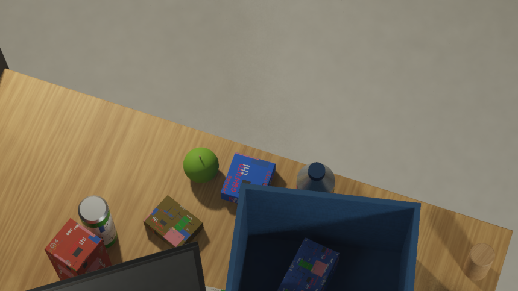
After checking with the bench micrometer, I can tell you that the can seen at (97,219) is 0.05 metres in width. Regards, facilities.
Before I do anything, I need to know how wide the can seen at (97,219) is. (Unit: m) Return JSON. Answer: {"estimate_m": 0.05}
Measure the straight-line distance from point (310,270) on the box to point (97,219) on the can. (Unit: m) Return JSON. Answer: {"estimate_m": 0.38}
